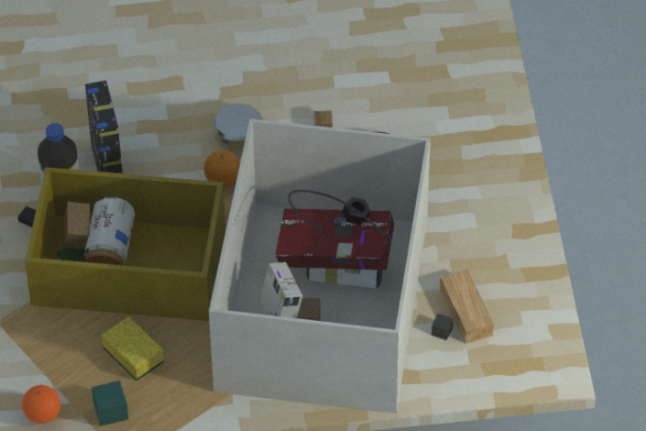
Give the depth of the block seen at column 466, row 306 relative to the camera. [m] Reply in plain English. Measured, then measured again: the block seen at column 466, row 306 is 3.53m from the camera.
From what you told me, 3.53m.
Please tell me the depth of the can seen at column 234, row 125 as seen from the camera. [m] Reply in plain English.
That's 3.71m.
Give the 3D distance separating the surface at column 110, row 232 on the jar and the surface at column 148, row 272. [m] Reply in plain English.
0.08m
